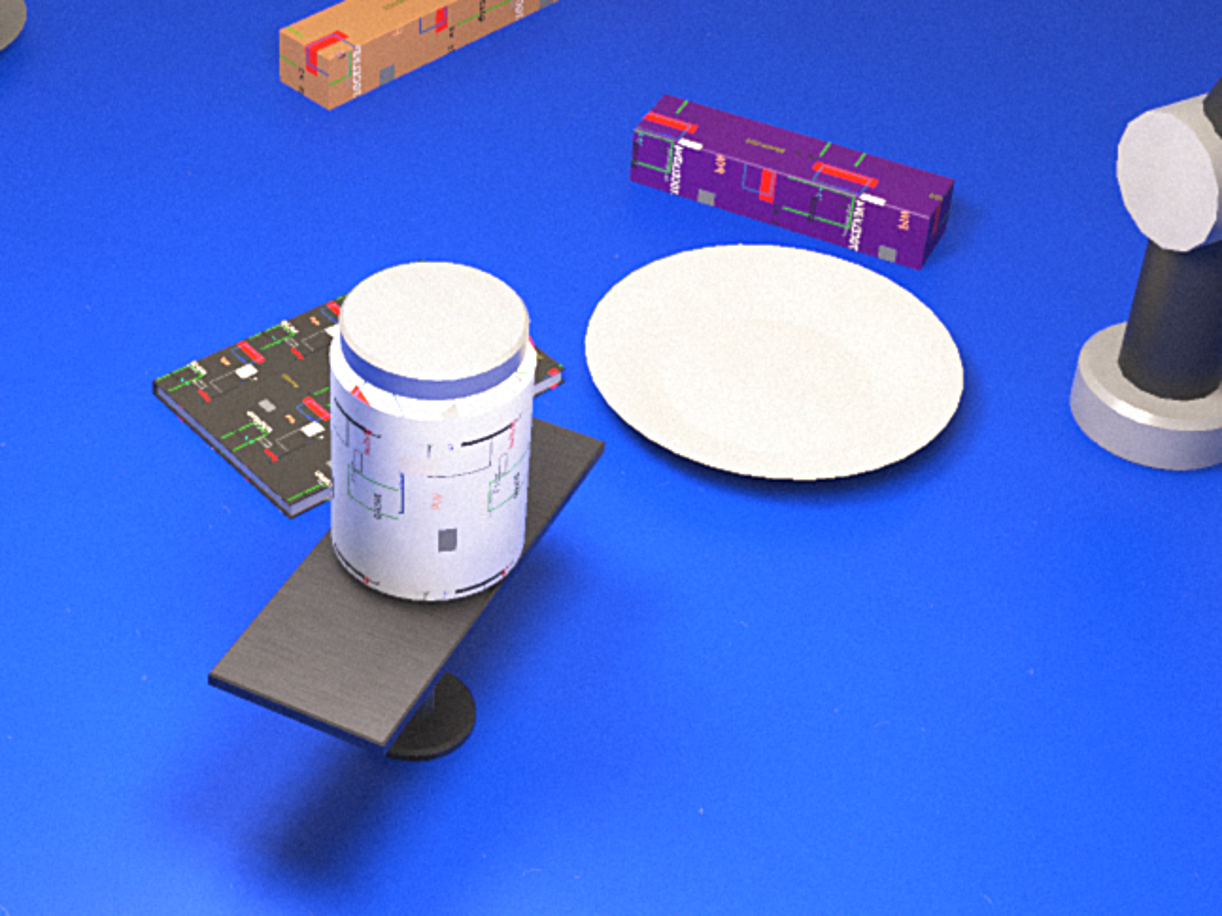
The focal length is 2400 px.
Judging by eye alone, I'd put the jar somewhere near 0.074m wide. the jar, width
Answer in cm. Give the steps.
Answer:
Depth: about 99.1 cm
Opposite edges: (331, 431), (529, 431)
Span in pixels = 529 - 331 = 198 px
Physical span = depth * span in pixels / focal length = 99.1 * 198 / 2400 = 8.2 cm
